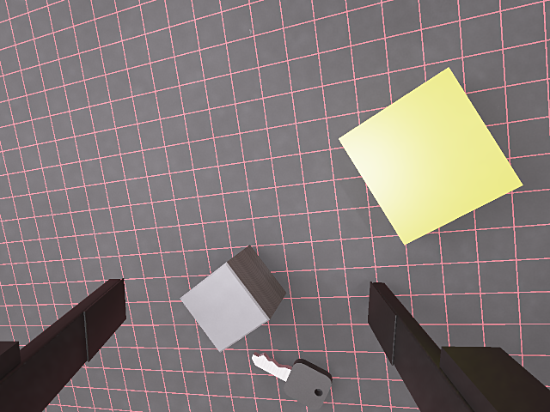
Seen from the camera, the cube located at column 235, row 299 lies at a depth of 0.144 metres.
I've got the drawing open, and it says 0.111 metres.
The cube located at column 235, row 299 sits 0.111 metres from the camera.
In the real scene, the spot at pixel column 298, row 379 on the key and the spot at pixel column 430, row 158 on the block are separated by 0.093 metres, point to point.
